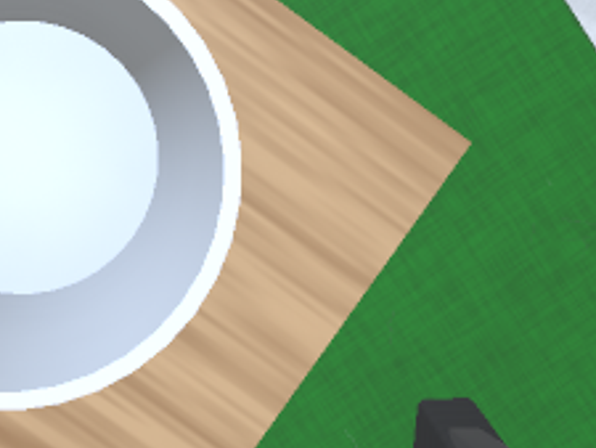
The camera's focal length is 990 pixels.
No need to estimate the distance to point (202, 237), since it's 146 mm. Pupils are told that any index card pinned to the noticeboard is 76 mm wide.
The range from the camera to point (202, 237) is 146 mm.
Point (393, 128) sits 234 mm from the camera.
